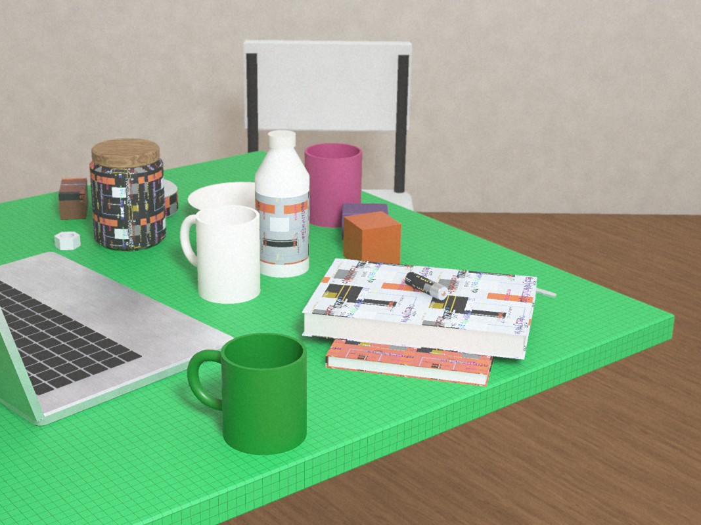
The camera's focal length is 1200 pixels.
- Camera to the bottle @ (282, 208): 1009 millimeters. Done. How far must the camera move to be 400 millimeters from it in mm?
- 609 millimeters.
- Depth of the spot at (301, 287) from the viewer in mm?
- 1012 millimeters.
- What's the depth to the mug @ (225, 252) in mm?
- 962 millimeters.
